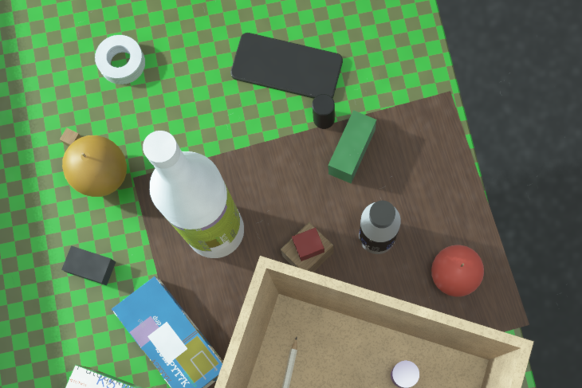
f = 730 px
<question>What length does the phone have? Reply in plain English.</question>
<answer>14.2cm end to end.</answer>
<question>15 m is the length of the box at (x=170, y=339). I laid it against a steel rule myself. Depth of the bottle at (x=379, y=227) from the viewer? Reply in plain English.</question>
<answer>I'd estimate 85.3cm.</answer>
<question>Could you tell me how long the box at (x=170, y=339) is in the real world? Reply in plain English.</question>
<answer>About 15.1cm, going by the photo. Is 15 m a typo?</answer>
